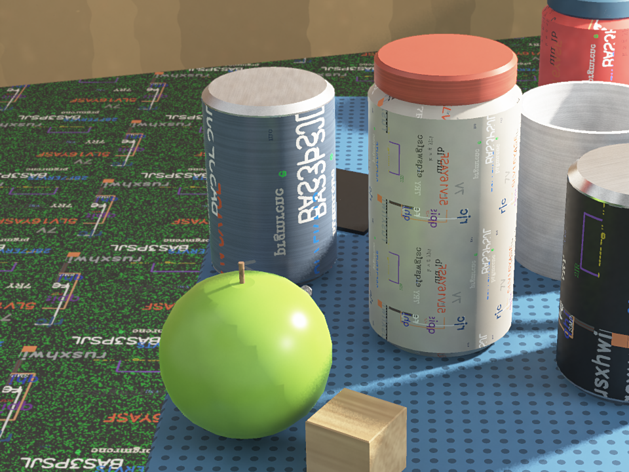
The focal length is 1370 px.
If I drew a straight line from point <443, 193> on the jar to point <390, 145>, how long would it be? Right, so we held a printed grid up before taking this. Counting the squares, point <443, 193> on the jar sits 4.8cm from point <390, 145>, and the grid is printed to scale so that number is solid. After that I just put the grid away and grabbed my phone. 4.8cm
